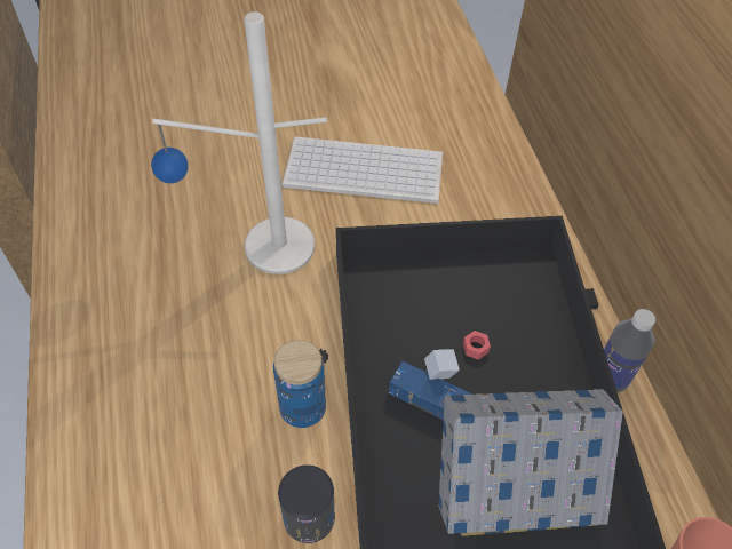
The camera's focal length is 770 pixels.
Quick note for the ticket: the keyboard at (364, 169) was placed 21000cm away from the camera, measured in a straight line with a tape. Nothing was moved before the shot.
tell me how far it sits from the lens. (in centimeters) It looks closer to 149cm, so I'd double-check that 21000cm.
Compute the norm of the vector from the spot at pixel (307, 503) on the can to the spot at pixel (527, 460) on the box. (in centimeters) roughly 29.1cm
